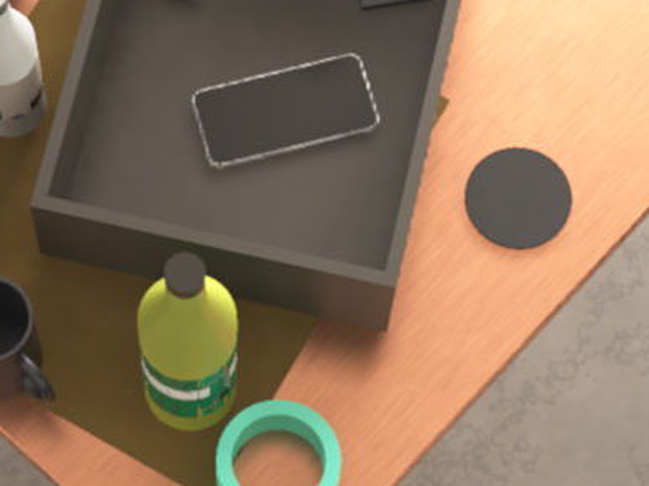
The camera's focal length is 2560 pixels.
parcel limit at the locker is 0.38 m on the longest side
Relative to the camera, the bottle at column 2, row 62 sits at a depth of 2.05 m.
